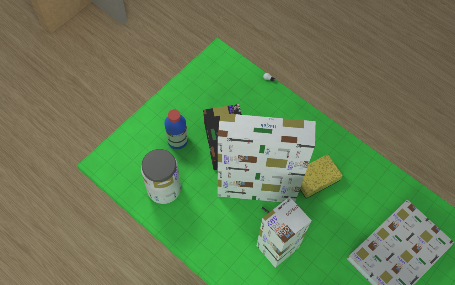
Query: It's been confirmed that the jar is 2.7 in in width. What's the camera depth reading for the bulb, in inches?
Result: 51.2 in.
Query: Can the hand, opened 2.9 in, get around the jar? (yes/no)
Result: Yes.
